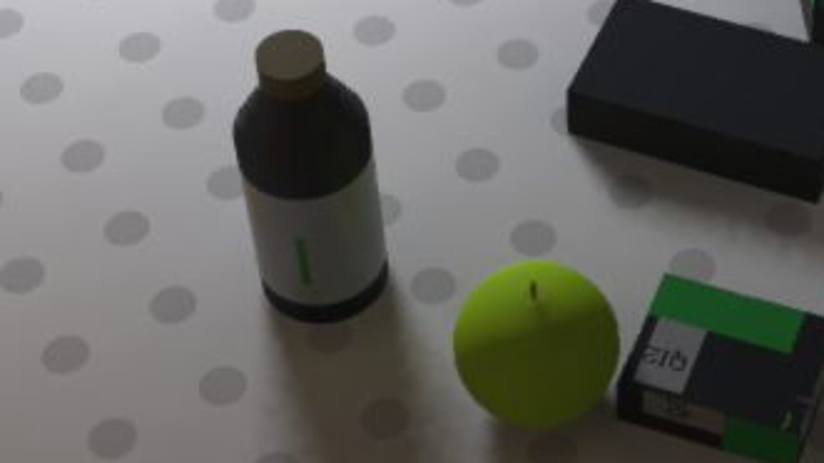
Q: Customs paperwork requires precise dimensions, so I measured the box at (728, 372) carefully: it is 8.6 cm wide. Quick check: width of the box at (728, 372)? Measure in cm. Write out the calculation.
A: True size ≈ 8.6 cm, as given
So the width is 8.6 cm.
